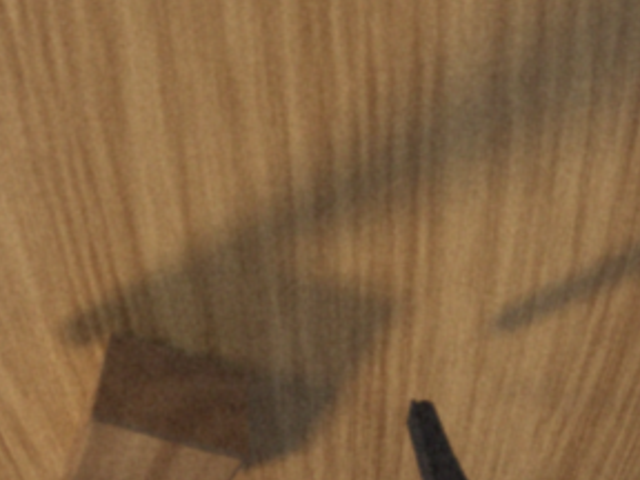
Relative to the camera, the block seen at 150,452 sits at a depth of 102 mm.
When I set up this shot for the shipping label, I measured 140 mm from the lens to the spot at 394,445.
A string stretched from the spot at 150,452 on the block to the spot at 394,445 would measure 61 mm.
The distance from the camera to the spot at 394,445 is 140 mm.
